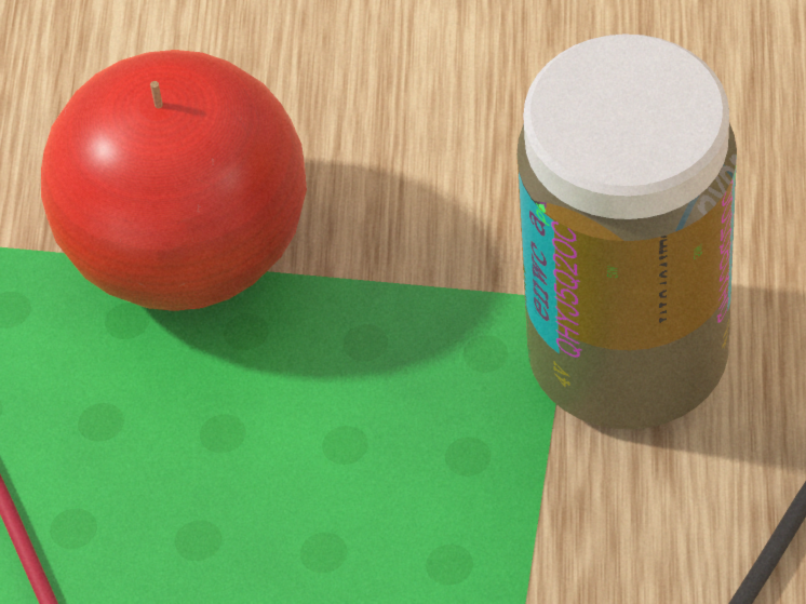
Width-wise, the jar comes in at 0.062 m.
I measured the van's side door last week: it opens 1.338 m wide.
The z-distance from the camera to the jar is 0.858 m.
